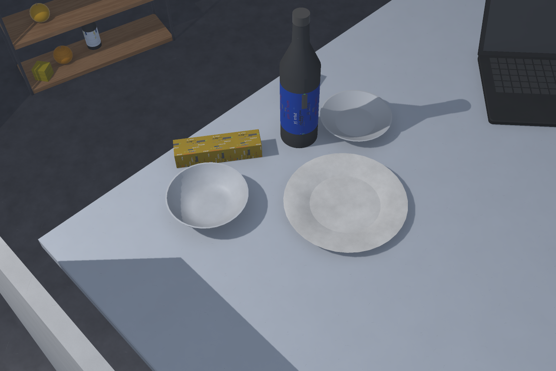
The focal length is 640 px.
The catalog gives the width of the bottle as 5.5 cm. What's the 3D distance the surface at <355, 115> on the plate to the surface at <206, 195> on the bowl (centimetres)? It comes to 27.1 cm.
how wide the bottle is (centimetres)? No need to estimate: it's 5.5 cm.
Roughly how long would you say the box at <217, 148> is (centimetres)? It's 12.6 cm long.
